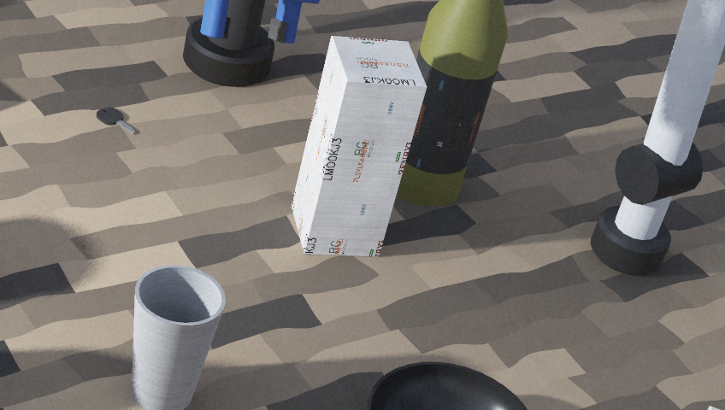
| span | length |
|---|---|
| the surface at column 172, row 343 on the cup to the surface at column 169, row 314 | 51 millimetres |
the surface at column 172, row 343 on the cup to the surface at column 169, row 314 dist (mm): 51
